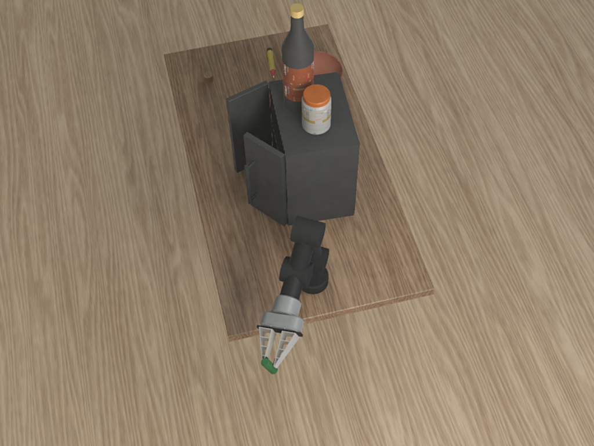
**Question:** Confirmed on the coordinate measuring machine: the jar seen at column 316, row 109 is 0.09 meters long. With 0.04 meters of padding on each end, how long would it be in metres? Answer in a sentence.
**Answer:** That would be 0.17 meters.

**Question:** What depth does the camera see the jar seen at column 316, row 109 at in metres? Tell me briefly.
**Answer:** 1.43 meters from the camera.

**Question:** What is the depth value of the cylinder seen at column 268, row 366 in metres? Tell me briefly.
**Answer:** 1.34 meters.

